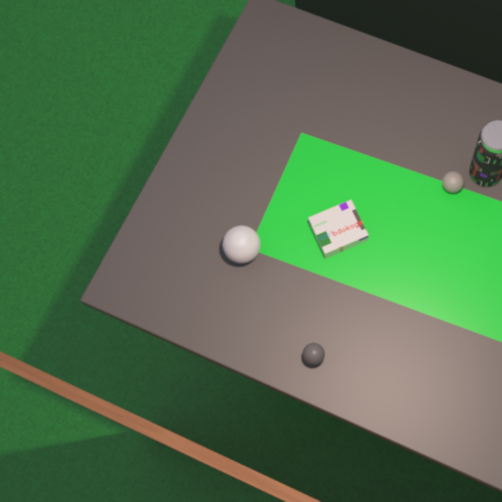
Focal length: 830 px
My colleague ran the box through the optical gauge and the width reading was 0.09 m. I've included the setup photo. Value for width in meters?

0.09 m

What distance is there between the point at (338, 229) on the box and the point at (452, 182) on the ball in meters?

0.23 m

